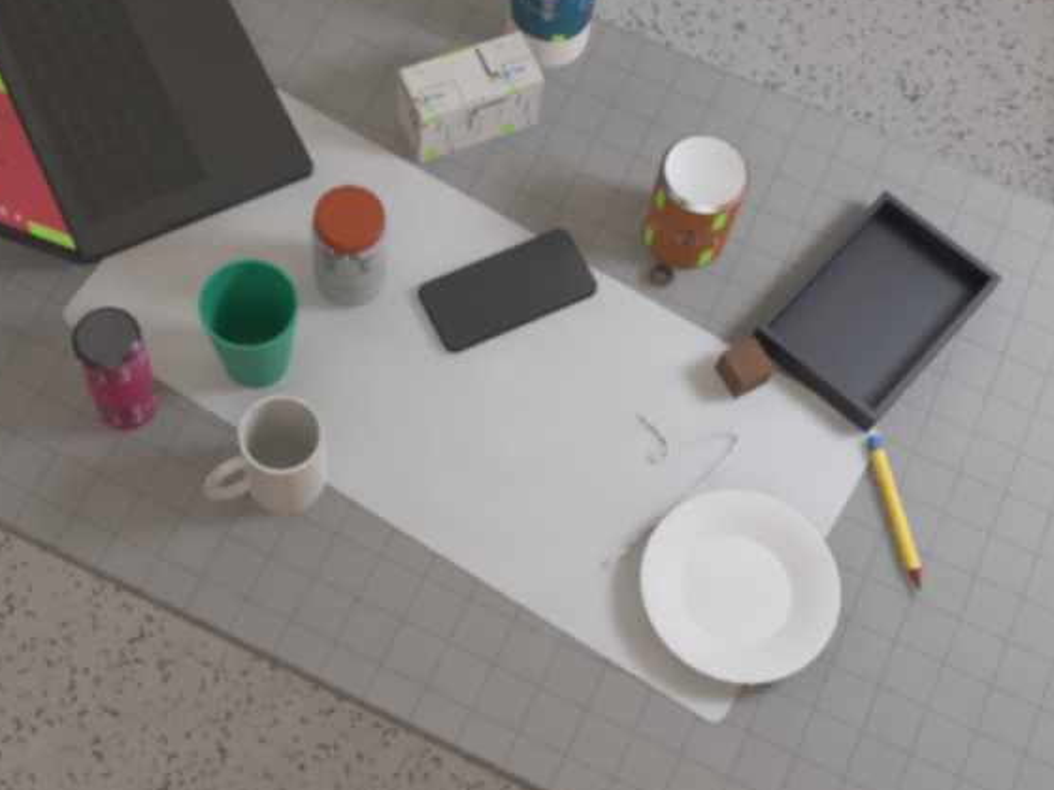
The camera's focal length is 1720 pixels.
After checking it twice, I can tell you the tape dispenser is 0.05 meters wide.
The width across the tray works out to 0.13 meters.
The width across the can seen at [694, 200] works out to 0.07 meters.
